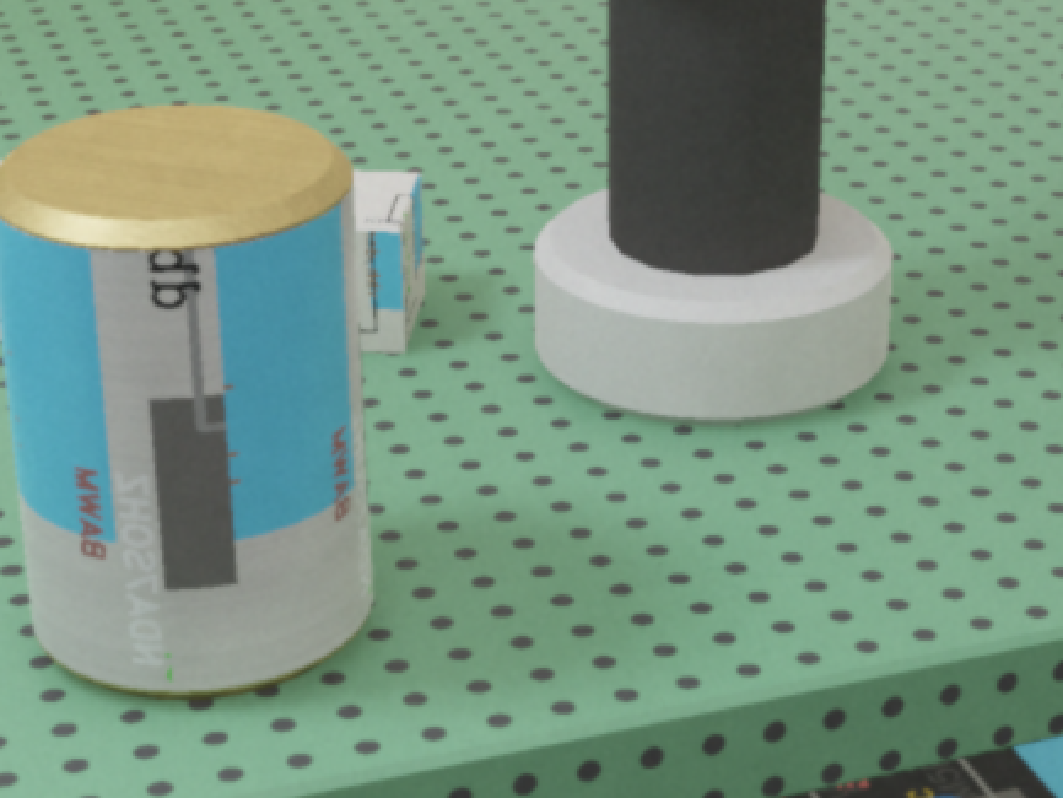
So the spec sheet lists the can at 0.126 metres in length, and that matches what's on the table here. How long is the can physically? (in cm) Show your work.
Physical size ≈ 12.6 cm (given)
Answer: 12.6 cm
